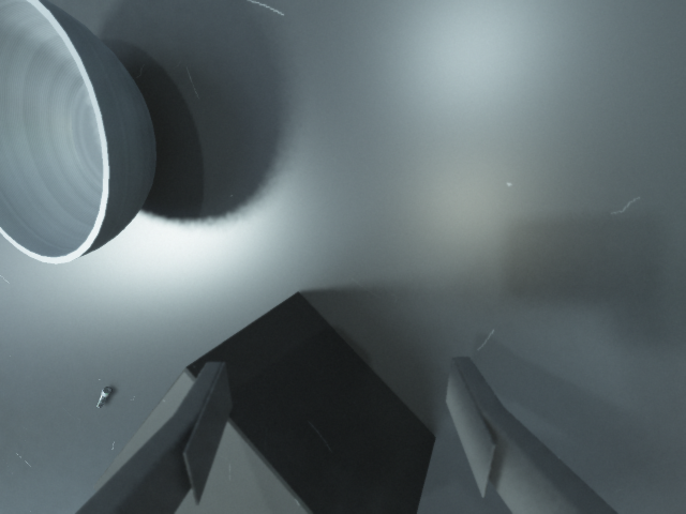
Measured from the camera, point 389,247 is 0.153 m away.
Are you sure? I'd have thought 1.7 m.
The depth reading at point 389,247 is 0.153 m.
